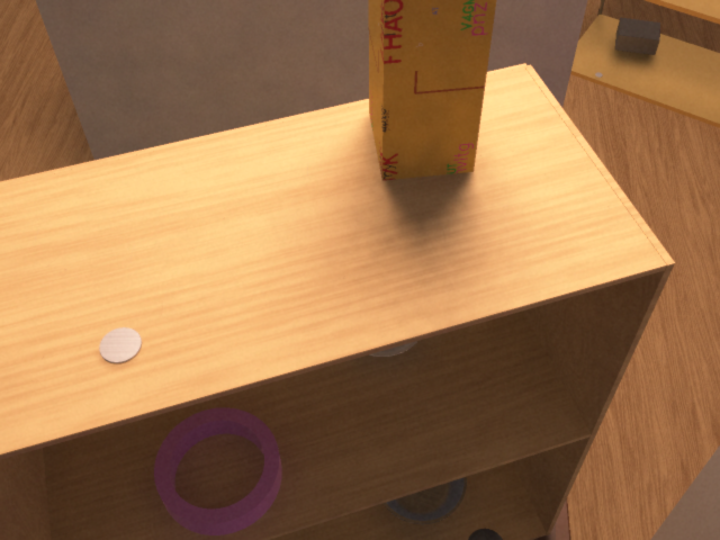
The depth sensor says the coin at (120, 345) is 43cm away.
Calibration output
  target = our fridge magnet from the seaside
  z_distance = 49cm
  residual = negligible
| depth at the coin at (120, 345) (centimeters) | 43 |
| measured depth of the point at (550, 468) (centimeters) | 72.6 |
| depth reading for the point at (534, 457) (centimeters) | 75.9 |
